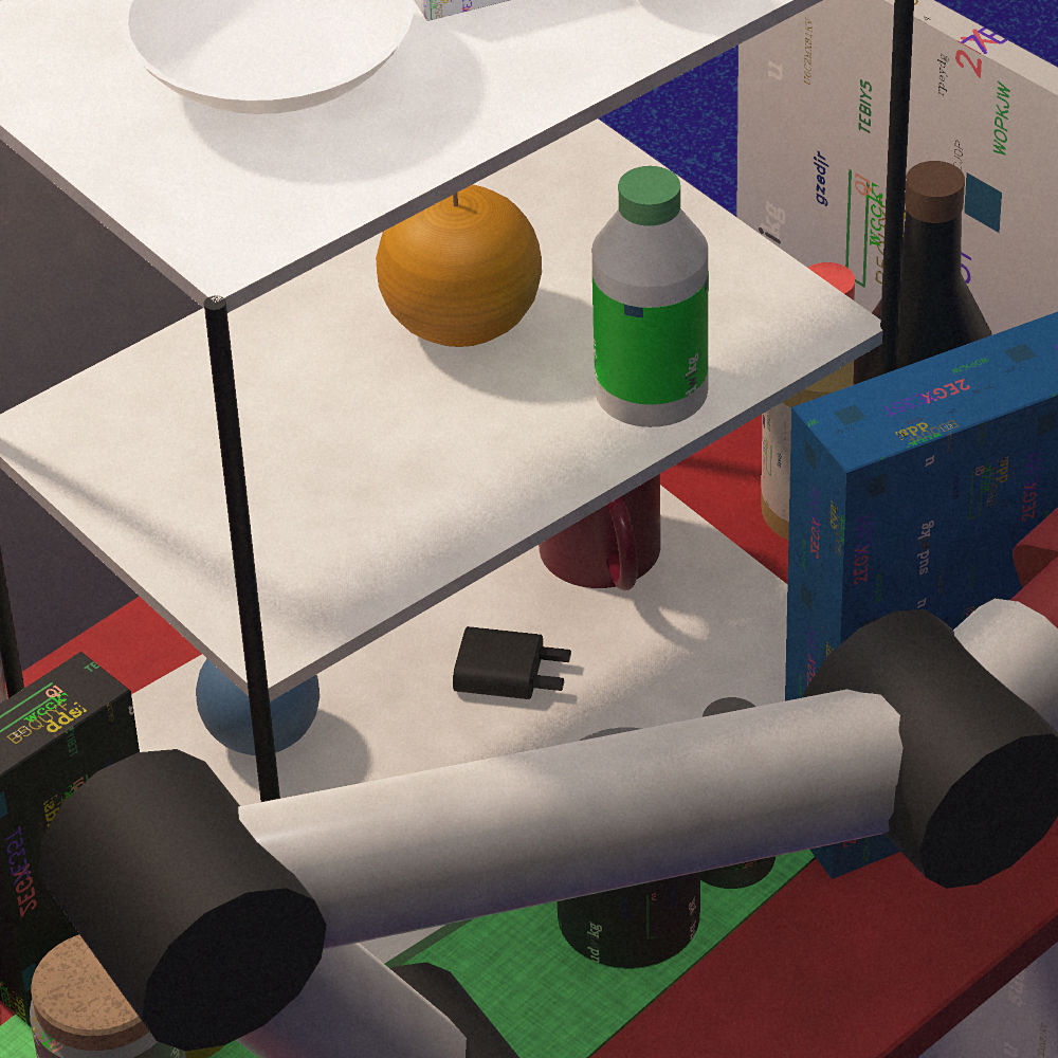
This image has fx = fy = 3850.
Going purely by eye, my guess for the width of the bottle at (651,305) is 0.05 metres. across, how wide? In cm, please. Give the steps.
Distance ≈ 187.4 cm
Edge pixels: (593, 296), (708, 296)
Span in pixels = 708 - 593 = 115 px
True span = distance × span in pixels / focal length = 187.4 × 115 / 3850 = 5.6 cm
